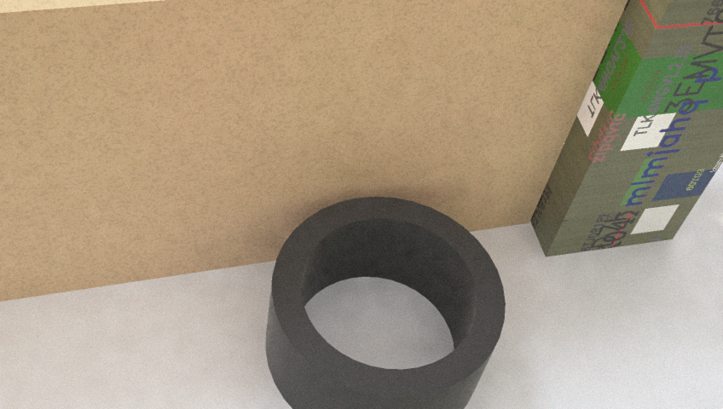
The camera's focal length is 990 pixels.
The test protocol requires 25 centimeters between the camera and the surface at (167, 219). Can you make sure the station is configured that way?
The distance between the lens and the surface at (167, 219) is 43 centimeters.
